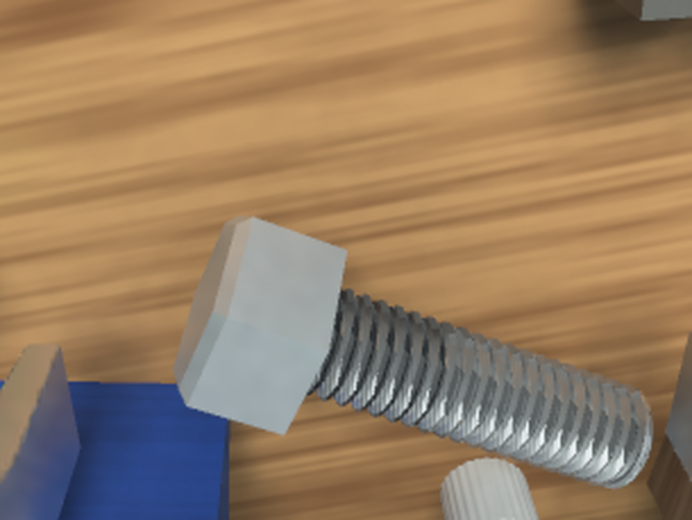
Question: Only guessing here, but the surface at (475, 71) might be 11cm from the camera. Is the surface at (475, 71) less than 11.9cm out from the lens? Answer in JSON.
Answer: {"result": false}

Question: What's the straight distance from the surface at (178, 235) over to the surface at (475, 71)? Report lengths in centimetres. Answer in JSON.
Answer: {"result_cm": 6}

